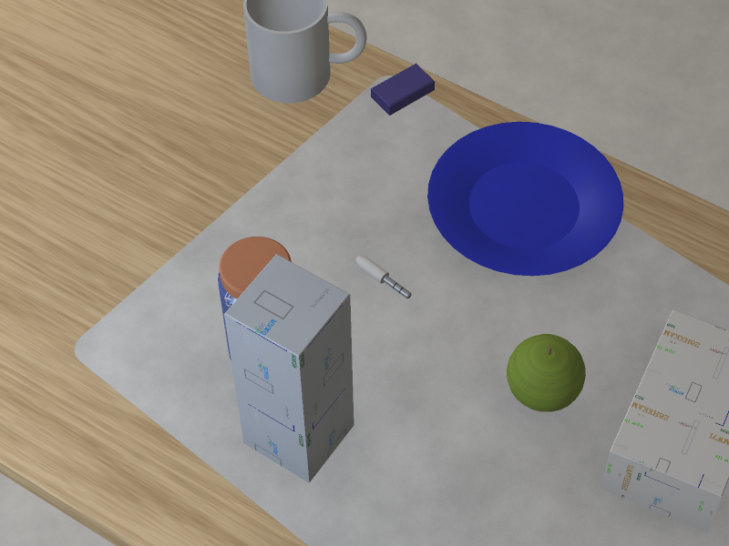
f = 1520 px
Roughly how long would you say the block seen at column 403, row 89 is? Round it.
~6cm.

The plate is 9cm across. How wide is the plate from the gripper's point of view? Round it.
9cm.

